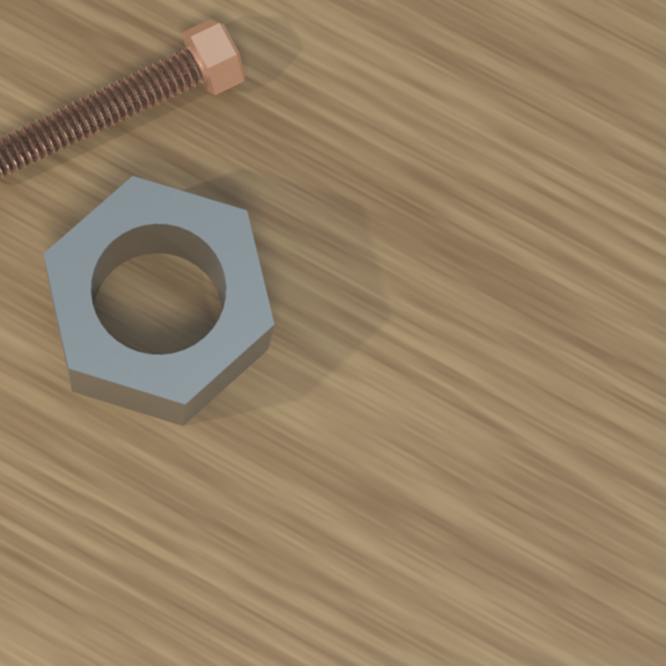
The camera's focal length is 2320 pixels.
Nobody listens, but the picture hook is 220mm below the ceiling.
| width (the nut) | 39mm. |
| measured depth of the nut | 433mm. |
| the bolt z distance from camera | 447mm. |
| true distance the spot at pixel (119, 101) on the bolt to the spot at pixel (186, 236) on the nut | 32mm. |
